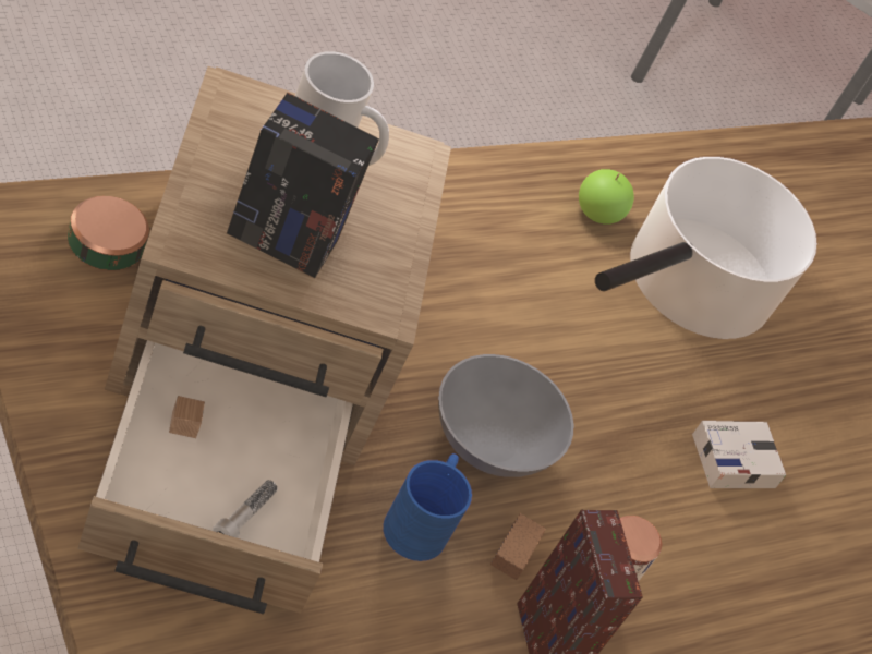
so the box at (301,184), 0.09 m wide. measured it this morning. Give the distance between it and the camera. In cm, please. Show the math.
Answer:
True size = 9.0 cm, as given
Edge pixels: (251, 160), (350, 209)
Size in pixels = sqrt((350 - 251)^2 + (209 - 160)^2) = 110 px
Focal length: about 1740 px
Depth = focal length * true size / size in pixels = 1740 * 9.0 / 110 = 142.4 cm
